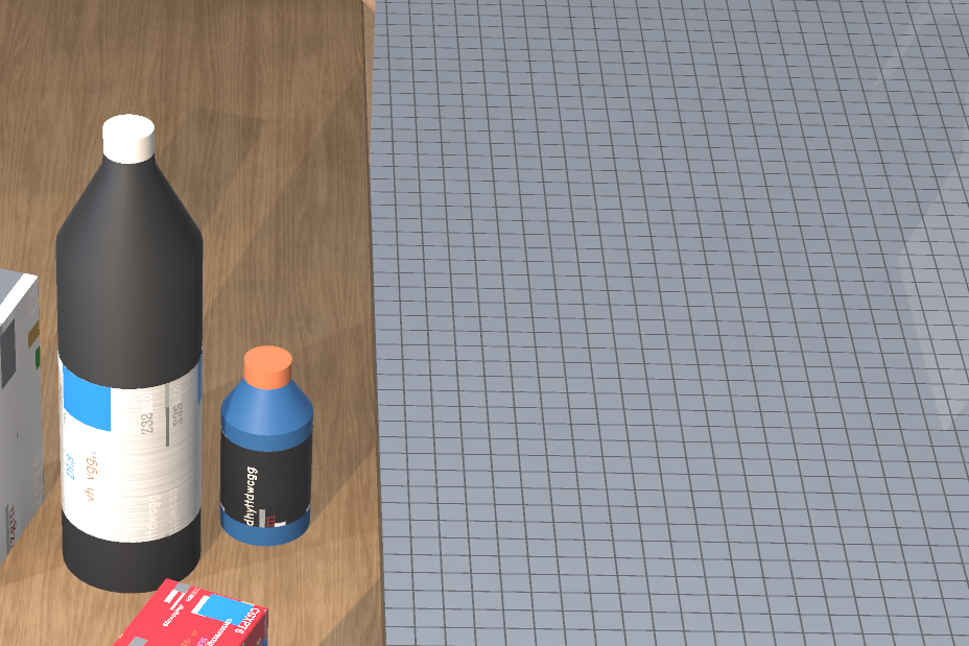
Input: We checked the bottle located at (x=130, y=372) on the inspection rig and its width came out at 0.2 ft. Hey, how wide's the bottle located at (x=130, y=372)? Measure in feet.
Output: 0.2
